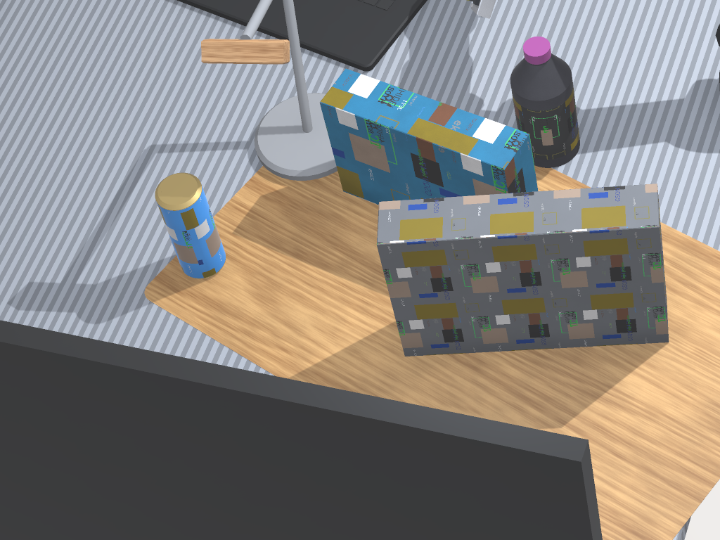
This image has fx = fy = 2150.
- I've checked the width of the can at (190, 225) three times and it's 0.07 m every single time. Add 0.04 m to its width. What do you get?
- 0.11 m
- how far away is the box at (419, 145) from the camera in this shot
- 3.17 m
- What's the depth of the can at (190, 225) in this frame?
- 3.23 m
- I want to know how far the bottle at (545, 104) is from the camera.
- 3.24 m
